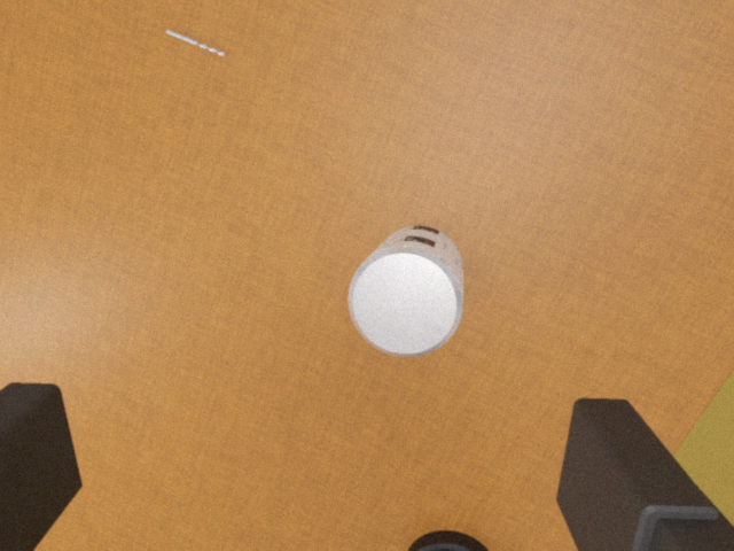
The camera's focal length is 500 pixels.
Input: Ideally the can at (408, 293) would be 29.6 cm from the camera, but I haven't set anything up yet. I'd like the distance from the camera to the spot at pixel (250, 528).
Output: 51.5 cm
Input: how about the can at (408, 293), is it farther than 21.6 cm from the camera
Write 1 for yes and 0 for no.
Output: 1
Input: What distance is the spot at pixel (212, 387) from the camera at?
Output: 48.5 cm
